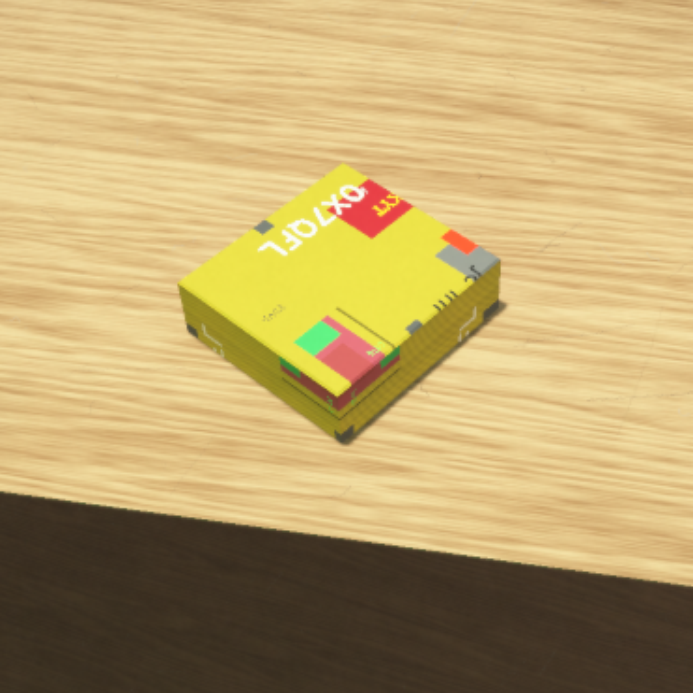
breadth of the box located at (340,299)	8cm
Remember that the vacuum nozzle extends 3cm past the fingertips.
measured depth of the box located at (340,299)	44cm
